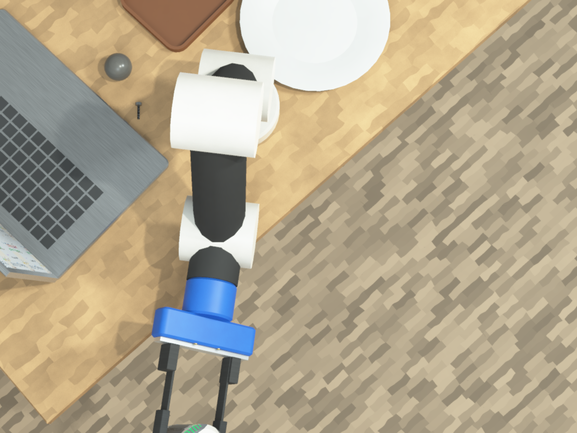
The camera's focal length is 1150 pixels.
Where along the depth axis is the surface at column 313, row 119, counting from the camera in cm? 165
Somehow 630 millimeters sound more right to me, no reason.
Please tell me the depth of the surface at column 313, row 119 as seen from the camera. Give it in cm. 165
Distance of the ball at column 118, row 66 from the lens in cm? 163
